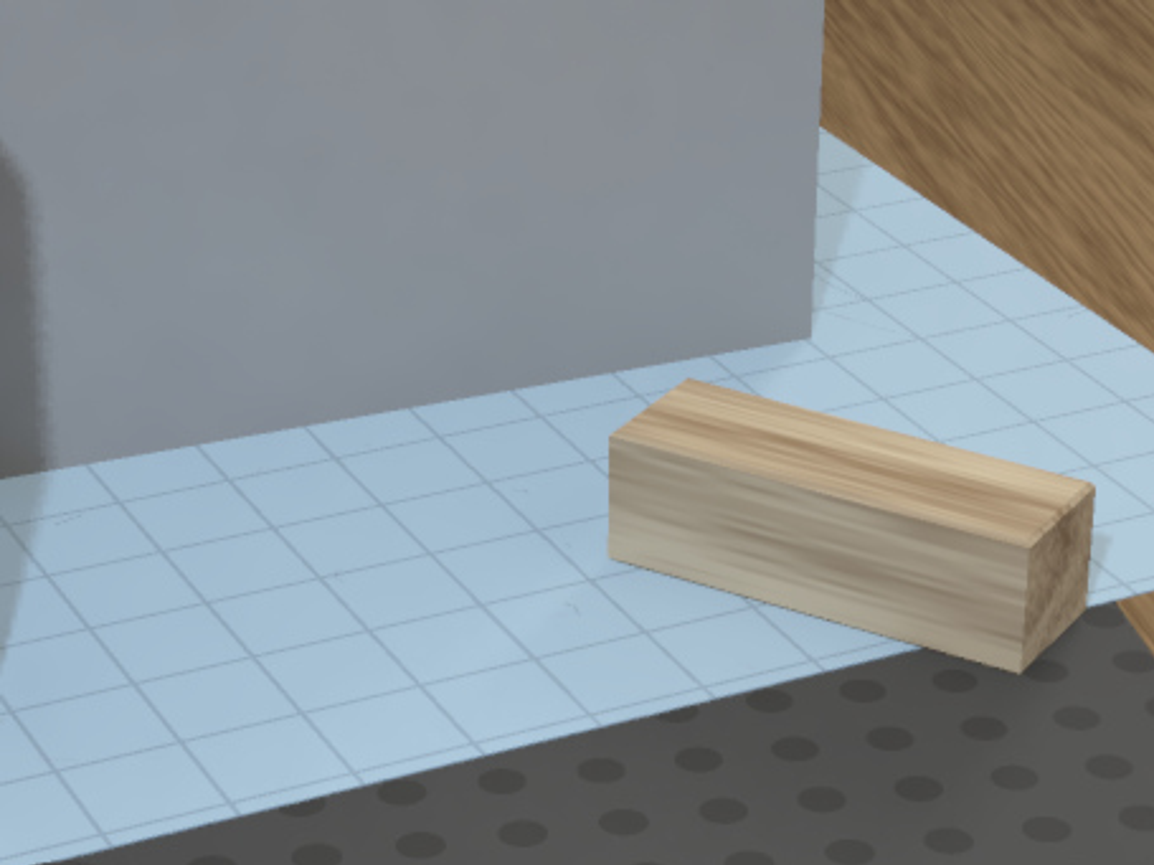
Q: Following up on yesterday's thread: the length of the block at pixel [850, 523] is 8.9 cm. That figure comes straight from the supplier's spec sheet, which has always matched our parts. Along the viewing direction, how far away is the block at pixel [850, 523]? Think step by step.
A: Real span = 8.9 cm (from the question)
Opposite edges: (608, 461), (1087, 587)
Span in pixels = sqrt((1087 - 608)**2 + (587 - 461)**2) = 495 px
Focal length ~ 3850 px
Distance = focal length * real span / span in pixels = 3850 * 8.9 / 495 = 69.2 cm
